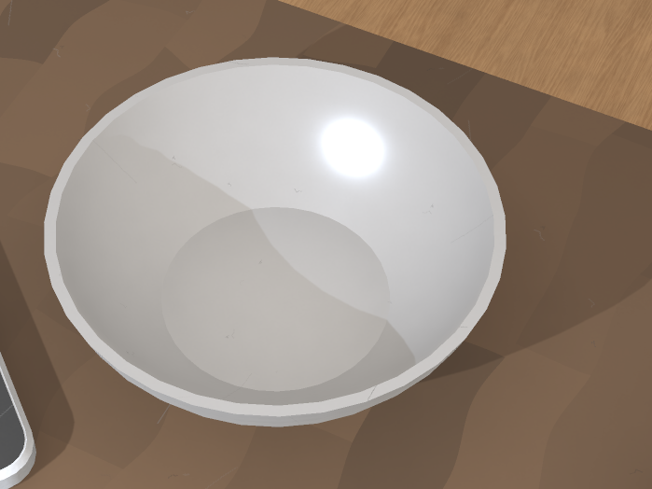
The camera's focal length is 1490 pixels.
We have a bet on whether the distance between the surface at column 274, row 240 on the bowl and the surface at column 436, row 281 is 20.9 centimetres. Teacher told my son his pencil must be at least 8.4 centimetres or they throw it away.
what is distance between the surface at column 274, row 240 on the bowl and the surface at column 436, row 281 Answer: 5 centimetres
